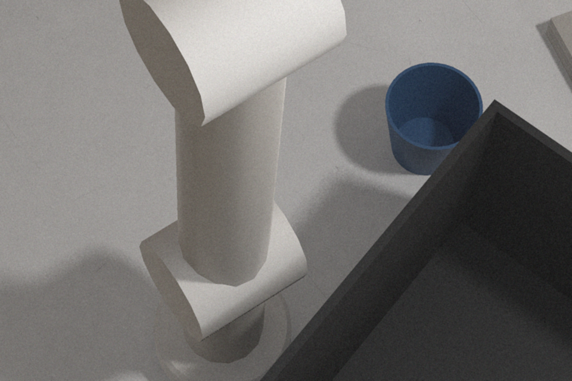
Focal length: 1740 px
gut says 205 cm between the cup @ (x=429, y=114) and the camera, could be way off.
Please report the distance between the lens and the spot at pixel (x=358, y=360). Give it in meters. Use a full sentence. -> Measured from the camera, the spot at pixel (x=358, y=360) is 1.5 m away.
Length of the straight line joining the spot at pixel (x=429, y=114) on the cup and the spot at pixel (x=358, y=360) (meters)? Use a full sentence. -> From the spot at pixel (x=429, y=114) on the cup to the spot at pixel (x=358, y=360) it is 0.25 m.
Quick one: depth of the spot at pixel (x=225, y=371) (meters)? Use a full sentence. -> The range from the camera to the spot at pixel (x=225, y=371) is 1.46 m.
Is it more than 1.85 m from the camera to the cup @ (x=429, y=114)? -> No
